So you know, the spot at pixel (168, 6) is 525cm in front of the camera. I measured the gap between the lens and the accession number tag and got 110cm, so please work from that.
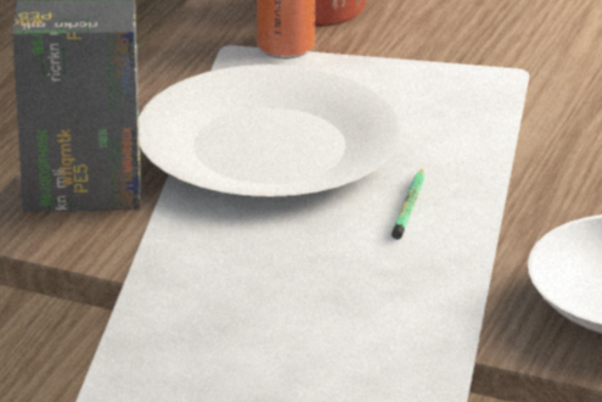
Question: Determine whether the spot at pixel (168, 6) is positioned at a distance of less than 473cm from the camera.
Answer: nope

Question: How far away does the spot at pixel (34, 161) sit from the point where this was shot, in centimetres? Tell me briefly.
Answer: Depth: 254cm.

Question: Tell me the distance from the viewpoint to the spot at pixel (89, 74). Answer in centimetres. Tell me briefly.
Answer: The depth is 249cm.

